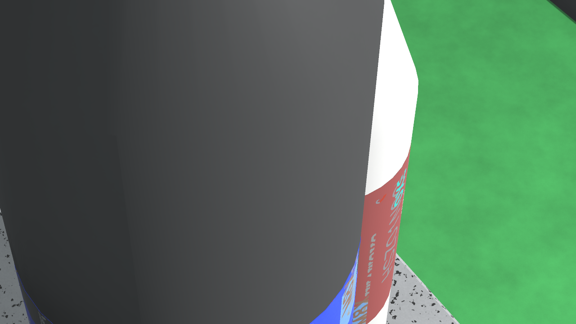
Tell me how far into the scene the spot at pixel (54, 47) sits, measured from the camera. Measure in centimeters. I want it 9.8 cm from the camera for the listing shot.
21.3 cm
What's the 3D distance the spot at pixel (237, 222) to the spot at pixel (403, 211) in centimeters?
130.5 cm
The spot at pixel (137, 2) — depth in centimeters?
20.6 cm
